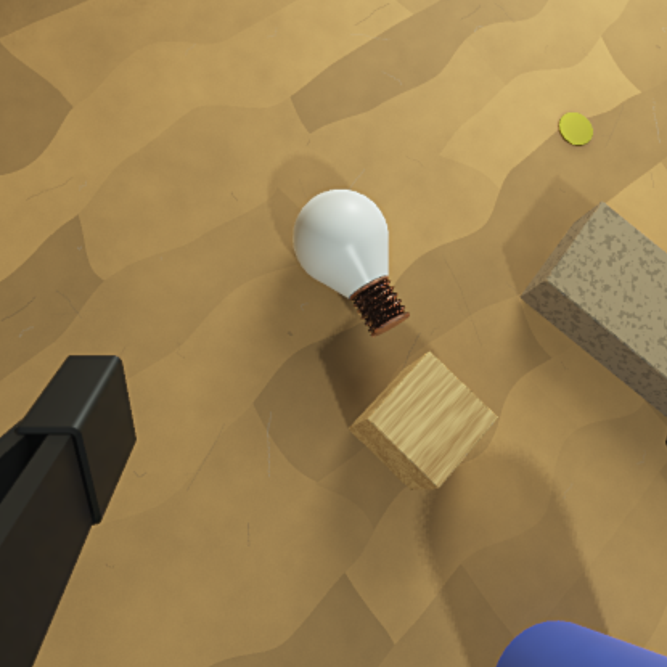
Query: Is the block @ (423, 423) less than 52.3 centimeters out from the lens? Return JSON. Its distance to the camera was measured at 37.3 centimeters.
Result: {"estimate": true}
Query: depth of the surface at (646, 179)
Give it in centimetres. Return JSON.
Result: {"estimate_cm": 51.7}
